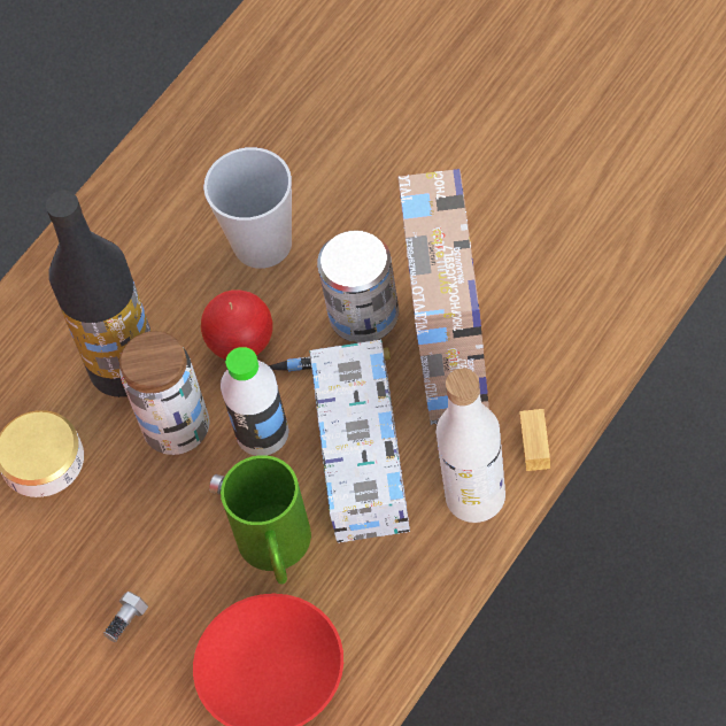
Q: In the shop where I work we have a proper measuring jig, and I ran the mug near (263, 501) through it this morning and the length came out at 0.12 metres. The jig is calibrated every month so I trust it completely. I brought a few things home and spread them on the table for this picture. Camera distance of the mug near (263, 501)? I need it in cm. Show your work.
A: Real span = 12.0 cm, as given
Edge pixels: (248, 457), (285, 568)
Apparent span = √((285 - 248)² + (568 - 457)²) = 117 px
Focal length ≈ 2180 px
Depth = focal length · real span / apparent span = 2180 · 12.0 / 117 = 223.6 cm
